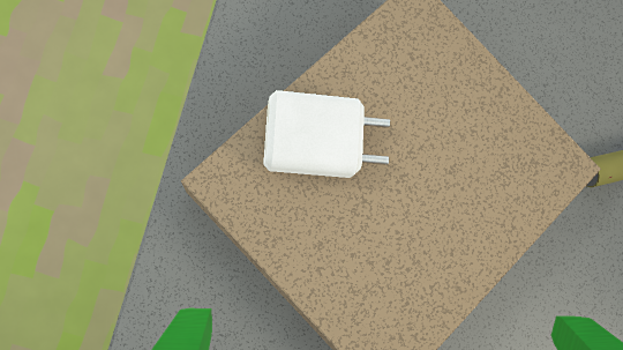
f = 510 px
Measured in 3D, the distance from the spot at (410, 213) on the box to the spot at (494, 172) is 2.1 inches.
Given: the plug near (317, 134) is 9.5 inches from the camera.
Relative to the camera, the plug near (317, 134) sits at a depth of 9.5 inches.
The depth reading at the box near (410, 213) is 10.4 inches.
